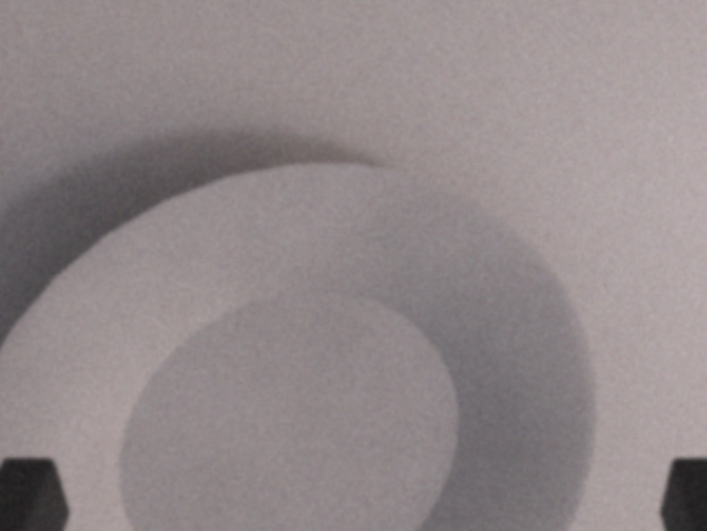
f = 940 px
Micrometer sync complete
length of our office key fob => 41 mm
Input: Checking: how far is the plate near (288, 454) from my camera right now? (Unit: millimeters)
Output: 234mm
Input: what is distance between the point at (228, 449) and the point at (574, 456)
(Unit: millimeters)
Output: 90mm
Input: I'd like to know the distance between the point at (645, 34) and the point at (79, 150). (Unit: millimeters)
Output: 139mm
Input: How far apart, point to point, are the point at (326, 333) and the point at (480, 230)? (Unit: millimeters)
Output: 45mm
